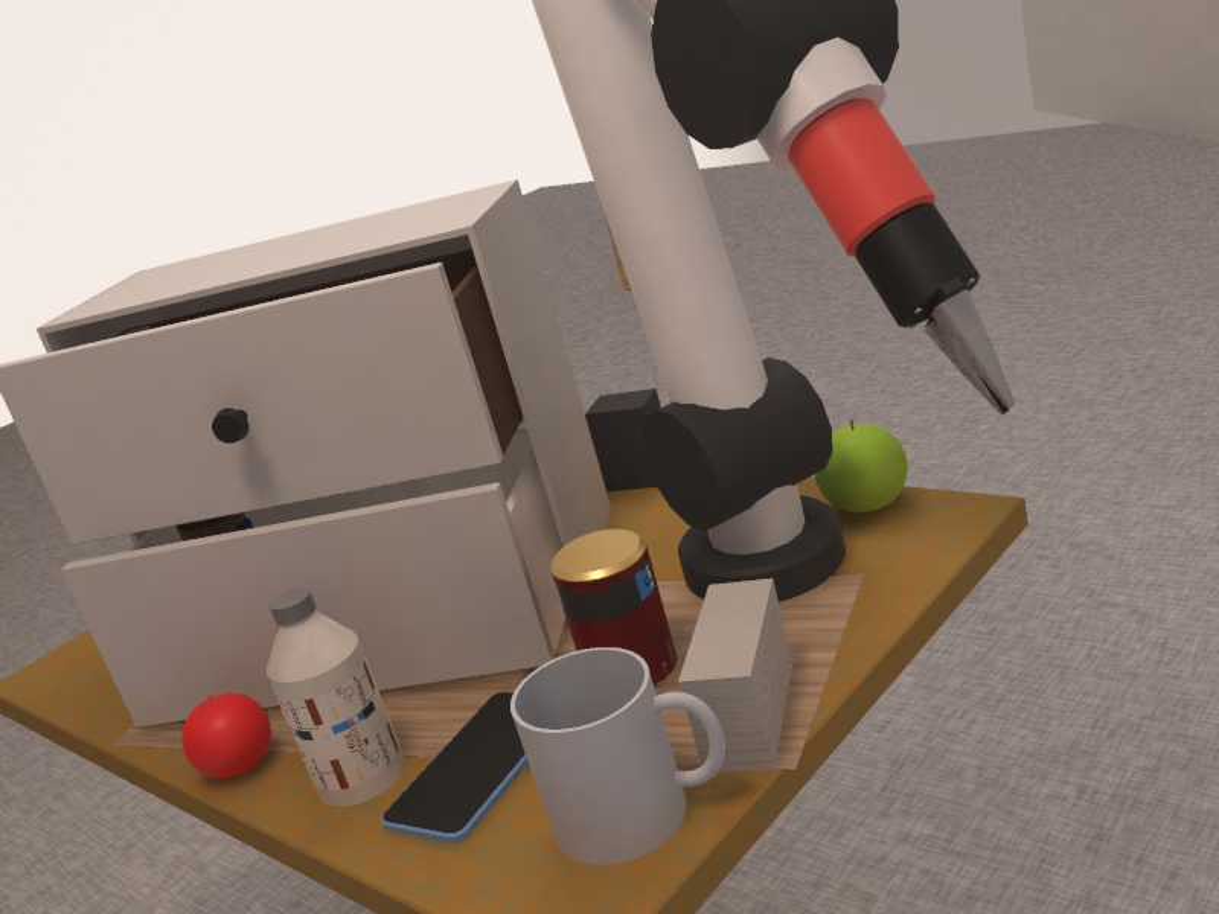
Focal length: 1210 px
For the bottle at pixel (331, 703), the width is 6.5 cm.
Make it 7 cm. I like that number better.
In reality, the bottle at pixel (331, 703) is 6.5 cm wide.
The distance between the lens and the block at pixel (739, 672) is 77.8 cm.
